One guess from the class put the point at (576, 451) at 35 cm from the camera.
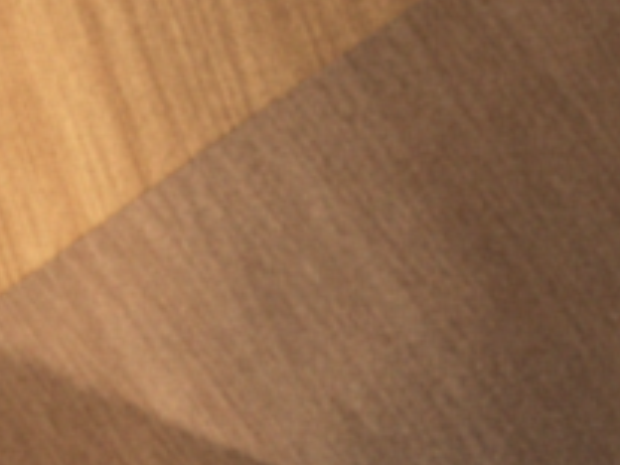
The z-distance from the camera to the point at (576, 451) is 27 cm.
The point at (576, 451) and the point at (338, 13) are 14 cm apart.
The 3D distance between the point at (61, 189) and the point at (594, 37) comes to 15 cm.
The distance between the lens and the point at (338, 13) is 27 cm.
